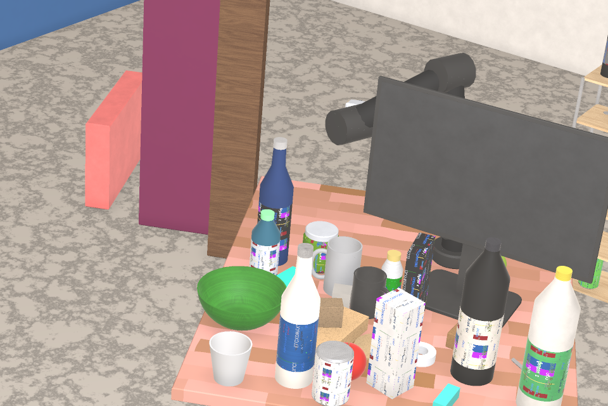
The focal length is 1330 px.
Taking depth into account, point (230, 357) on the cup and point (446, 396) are 0.43 metres apart.
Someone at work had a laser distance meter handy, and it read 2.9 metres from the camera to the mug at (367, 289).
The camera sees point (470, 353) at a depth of 2.71 metres.
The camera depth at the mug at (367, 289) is 2.9 metres.
